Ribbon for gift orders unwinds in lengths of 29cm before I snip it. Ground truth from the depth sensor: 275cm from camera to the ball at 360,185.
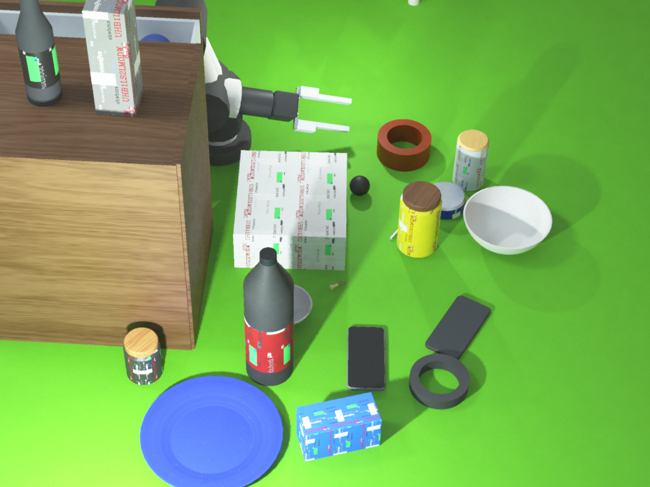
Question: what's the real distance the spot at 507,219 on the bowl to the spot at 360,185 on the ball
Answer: Straight line: 31cm.

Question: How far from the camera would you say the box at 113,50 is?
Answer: The depth is 212cm.

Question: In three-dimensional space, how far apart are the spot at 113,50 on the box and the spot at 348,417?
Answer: Straight line: 74cm.

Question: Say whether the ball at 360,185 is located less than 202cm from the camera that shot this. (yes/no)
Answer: No

